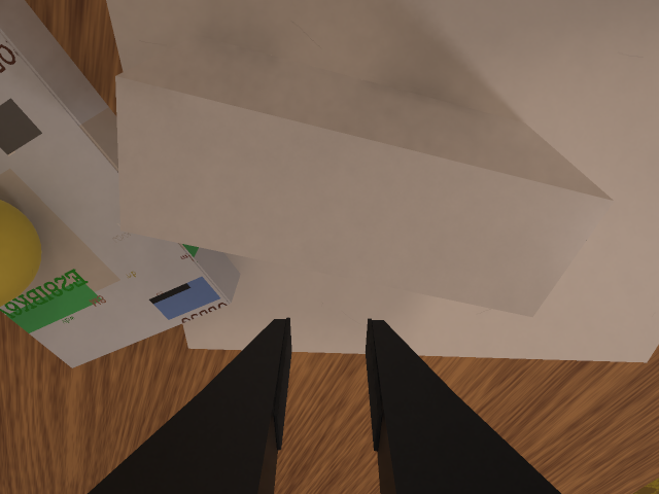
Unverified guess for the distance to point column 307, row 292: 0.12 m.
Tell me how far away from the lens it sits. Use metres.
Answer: 0.28
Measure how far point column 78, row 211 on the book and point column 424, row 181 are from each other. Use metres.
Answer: 0.18
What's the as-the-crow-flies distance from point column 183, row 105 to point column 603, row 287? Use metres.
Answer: 0.27
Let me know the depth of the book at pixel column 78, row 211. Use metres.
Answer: 0.22
